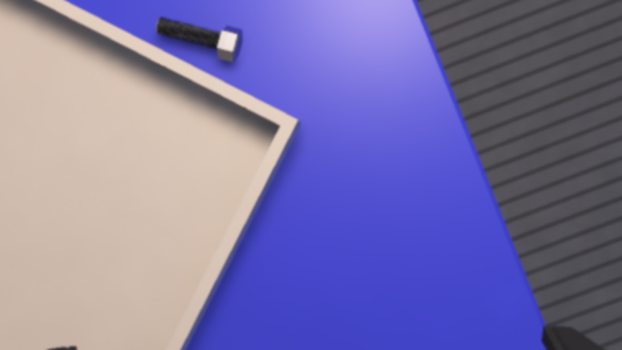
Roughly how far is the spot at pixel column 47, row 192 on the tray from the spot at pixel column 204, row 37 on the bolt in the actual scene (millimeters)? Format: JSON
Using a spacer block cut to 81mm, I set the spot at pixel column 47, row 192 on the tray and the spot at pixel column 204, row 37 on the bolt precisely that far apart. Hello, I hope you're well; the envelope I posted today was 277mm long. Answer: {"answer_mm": 81}
